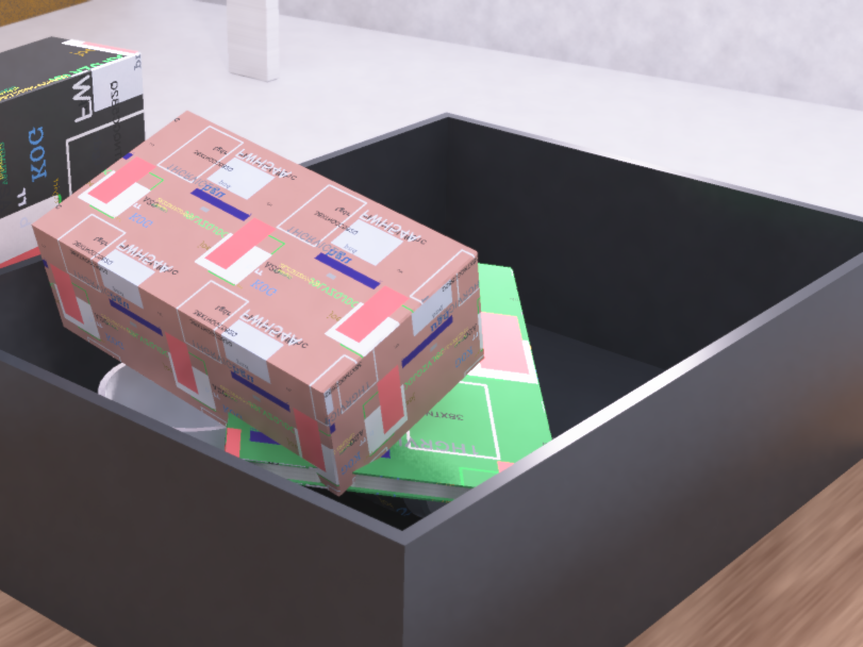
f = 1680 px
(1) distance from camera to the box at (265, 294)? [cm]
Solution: roughly 68.7 cm
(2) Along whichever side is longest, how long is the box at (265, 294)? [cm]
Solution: roughly 18.5 cm
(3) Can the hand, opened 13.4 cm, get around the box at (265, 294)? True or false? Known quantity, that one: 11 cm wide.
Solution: true
